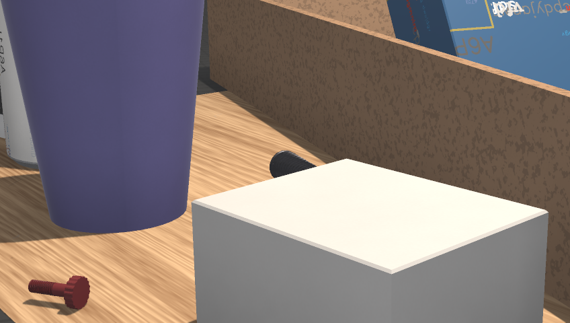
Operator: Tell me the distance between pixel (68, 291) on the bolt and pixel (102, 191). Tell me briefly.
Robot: I'd say 8.4 cm.
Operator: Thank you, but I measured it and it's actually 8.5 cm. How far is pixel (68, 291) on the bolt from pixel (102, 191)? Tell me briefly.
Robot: You said it's 8.5 cm.
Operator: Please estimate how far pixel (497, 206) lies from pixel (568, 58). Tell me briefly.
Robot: I get 22.8 cm.
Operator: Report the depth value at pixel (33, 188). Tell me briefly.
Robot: 51.5 cm.
